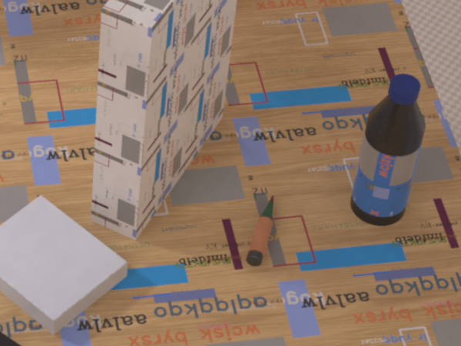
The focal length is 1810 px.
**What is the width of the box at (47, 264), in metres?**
0.13 metres

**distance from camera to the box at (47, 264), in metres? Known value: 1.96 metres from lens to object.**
1.96 metres

